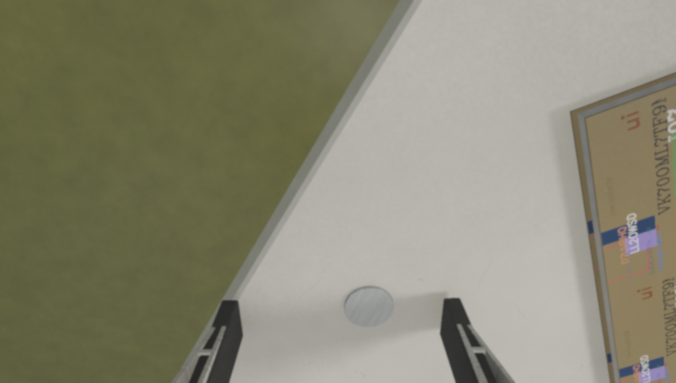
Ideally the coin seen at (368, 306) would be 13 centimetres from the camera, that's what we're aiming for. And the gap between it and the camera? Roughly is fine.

17 centimetres

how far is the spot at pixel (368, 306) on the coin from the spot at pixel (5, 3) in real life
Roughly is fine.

101 centimetres

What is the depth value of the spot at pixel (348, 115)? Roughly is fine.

14 centimetres

